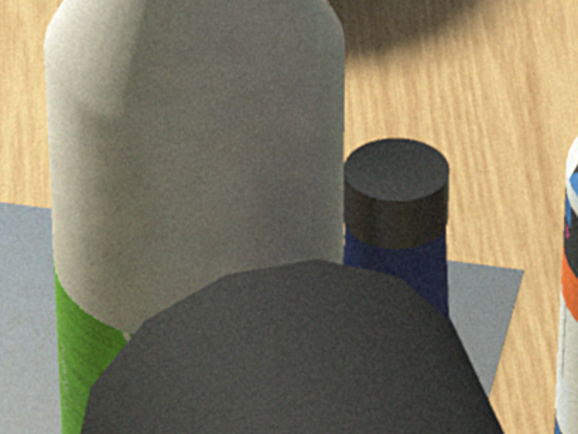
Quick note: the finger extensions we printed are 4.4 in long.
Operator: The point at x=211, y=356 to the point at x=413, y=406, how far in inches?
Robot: ~1.4 in
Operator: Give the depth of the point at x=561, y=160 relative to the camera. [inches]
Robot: Roughly 61.7 in from the viewpoint.
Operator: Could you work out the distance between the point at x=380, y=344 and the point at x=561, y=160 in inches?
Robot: Around 35.1 in.
